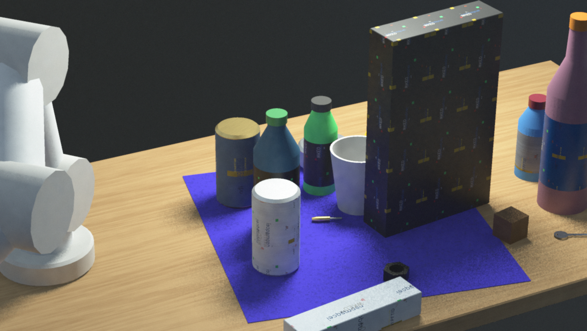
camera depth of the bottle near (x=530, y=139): 2.37 metres.
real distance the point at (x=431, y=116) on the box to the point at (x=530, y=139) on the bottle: 0.24 metres.
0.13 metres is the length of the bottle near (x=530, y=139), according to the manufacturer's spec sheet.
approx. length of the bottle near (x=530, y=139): 0.13 metres.
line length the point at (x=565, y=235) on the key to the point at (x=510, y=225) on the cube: 0.09 metres.
